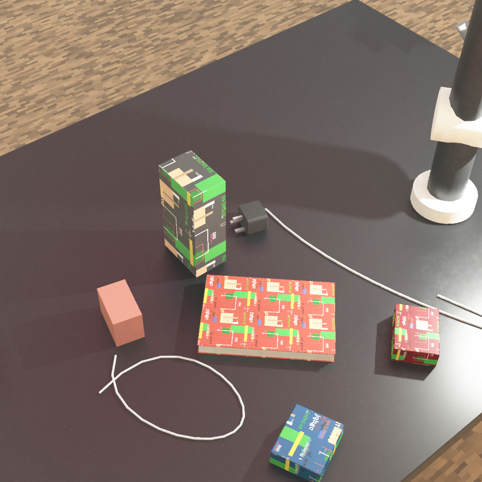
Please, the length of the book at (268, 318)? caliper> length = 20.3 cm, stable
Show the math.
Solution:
Actual size ≈ 20.3 cm (your figure)
There's nothing to calculate: the length is 20.3 cm.
